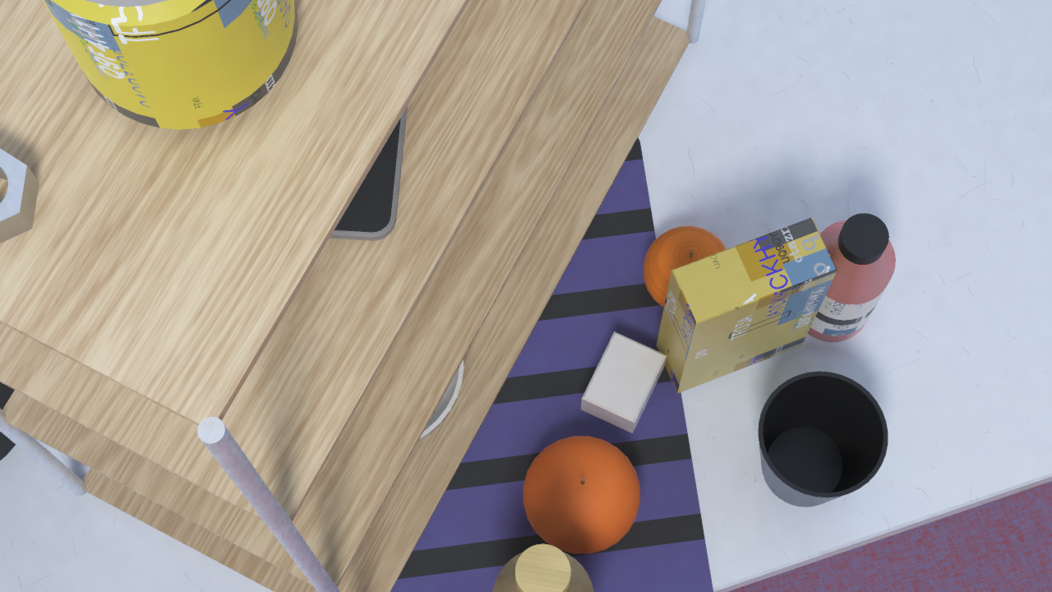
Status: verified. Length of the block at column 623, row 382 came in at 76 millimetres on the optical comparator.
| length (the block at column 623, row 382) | 76 millimetres |
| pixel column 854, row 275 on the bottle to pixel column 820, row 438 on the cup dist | 181 millimetres |
